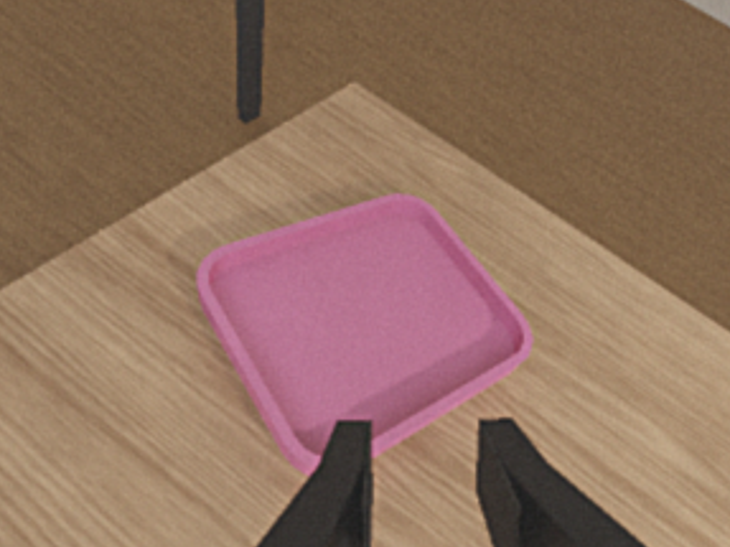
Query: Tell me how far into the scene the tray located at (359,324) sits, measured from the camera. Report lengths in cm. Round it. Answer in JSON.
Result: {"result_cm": 33}
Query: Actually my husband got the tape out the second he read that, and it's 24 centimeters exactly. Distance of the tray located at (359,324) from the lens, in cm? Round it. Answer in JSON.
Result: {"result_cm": 24}
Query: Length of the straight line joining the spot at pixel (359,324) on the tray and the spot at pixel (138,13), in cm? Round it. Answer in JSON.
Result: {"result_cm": 157}
